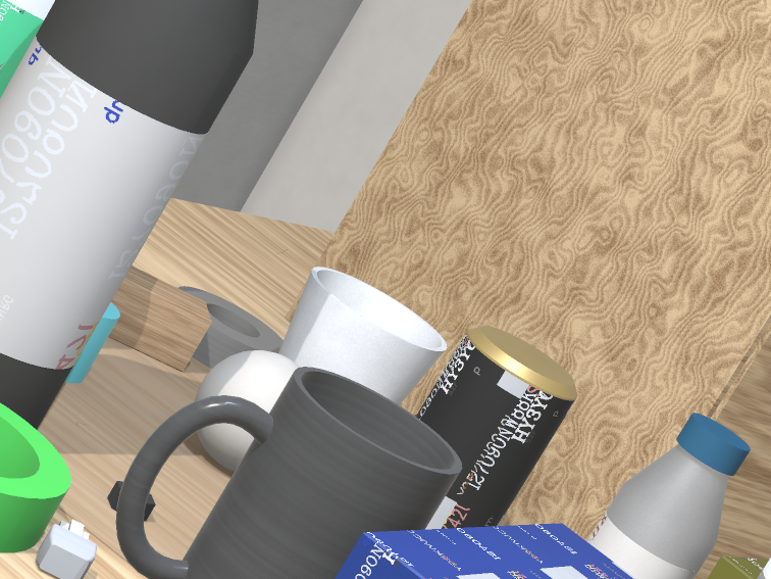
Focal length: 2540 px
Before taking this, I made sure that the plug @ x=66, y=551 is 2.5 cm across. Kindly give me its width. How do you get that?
Actual span ≈ 2.5 cm (from the question)
There's nothing to calculate: the width is 2.5 cm.
